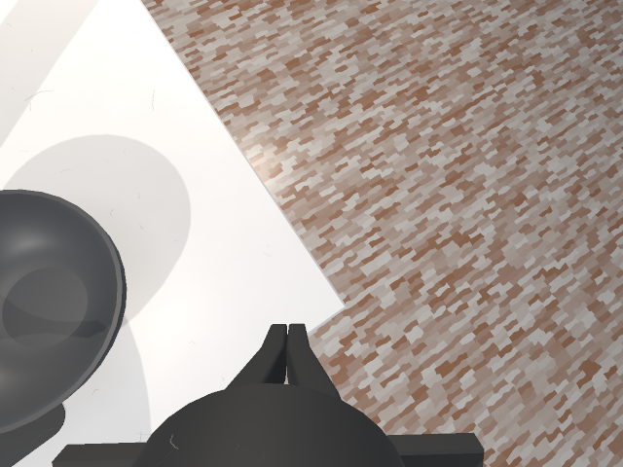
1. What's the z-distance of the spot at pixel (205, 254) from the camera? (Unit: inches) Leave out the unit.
10.9
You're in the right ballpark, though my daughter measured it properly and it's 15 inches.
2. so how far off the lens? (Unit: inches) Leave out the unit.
15
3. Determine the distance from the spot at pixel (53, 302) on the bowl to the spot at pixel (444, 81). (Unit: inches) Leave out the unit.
65.9
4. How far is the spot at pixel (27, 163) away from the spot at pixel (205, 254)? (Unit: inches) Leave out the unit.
9.1
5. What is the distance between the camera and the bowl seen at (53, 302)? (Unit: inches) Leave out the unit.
13.7
